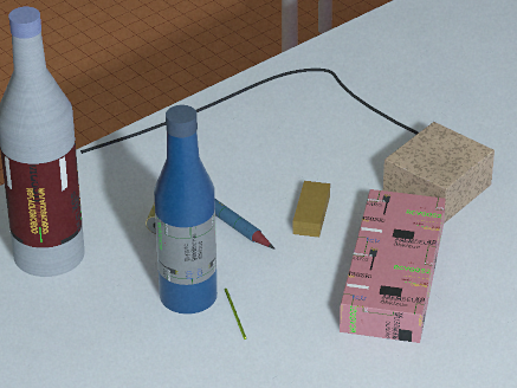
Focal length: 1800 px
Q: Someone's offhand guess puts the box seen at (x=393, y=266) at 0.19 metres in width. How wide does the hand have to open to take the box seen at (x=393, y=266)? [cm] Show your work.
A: Depth: about 183.0 cm
Endpoints: (352, 257), (433, 273)
Size in the image = sqrt((433 - 352)^2 + (273 - 257)^2) = 83 px
Actual size = depth * size in the image / focal length = 183.0 * 83 / 1800 = 8.4 cm
